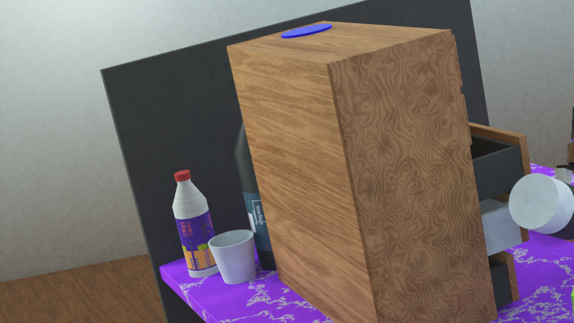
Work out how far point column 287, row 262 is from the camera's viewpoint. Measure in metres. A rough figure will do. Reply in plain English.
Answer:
The distance between the lens and point column 287, row 262 is 1.6 meters.
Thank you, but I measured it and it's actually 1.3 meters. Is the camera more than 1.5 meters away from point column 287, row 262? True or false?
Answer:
False.
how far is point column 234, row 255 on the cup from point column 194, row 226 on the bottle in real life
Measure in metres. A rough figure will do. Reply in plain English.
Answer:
The vector from point column 194, row 226 on the bottle to point column 234, row 255 on the cup has a length of 0.1 meters.
